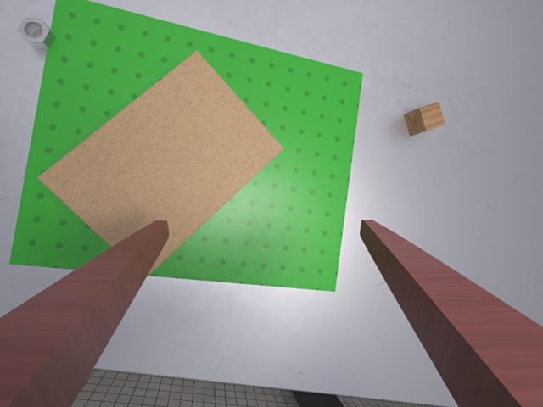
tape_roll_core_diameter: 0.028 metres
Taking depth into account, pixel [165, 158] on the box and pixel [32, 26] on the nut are 0.157 metres apart.
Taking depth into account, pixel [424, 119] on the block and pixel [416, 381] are 0.276 metres apart.
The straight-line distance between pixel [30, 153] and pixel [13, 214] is 0.052 metres.
